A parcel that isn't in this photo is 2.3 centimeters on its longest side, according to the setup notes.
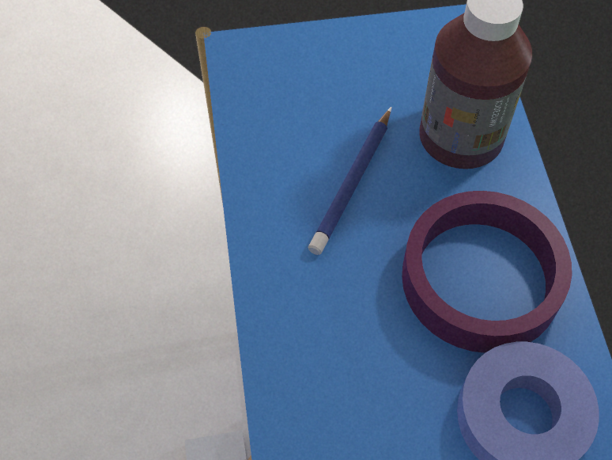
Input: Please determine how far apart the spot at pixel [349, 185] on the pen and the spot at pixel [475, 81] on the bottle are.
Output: 10.2 centimeters
